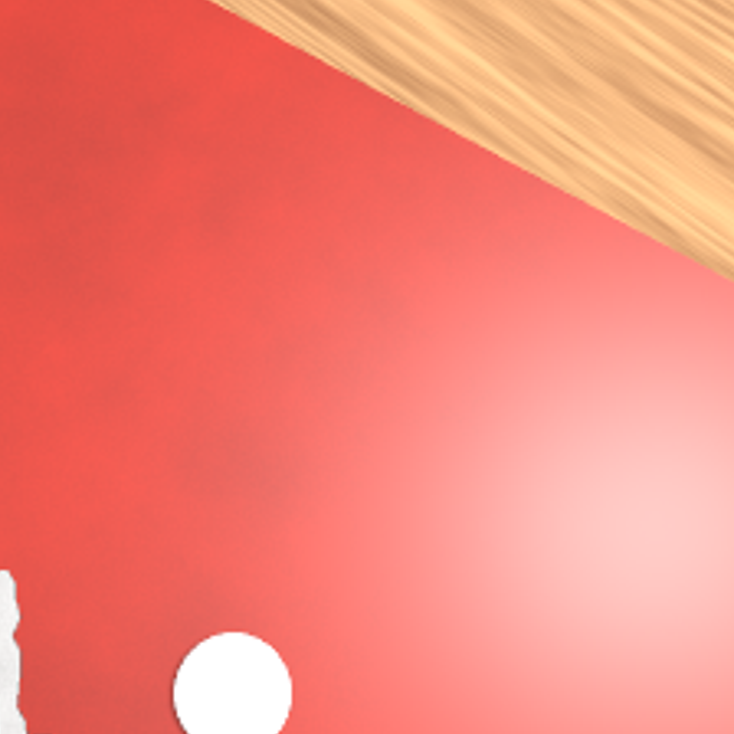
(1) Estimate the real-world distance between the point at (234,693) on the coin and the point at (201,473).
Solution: about 4.7 centimetres
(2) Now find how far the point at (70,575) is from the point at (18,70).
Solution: about 12 centimetres
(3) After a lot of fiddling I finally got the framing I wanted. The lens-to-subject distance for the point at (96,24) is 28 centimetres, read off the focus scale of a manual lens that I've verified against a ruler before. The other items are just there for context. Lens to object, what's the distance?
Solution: 28 centimetres
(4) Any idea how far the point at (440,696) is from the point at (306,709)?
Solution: about 2.9 centimetres
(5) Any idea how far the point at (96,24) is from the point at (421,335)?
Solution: about 11.3 centimetres
